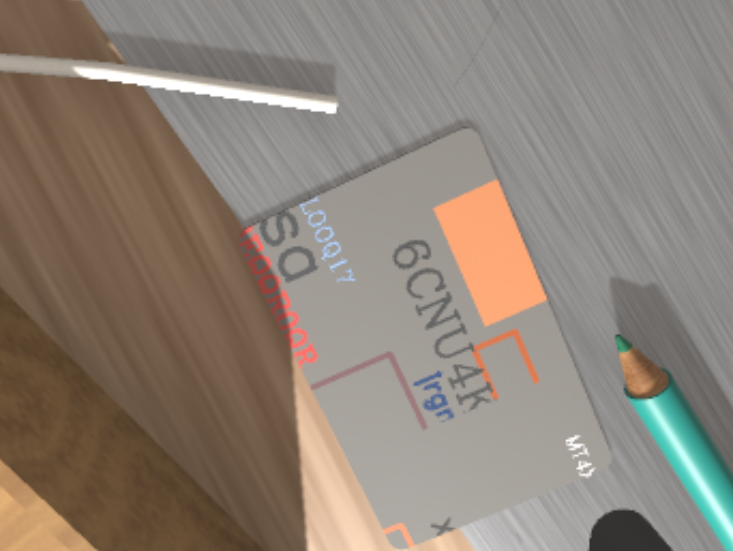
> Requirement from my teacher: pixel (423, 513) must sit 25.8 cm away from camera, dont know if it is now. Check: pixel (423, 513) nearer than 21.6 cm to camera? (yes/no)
Yes.
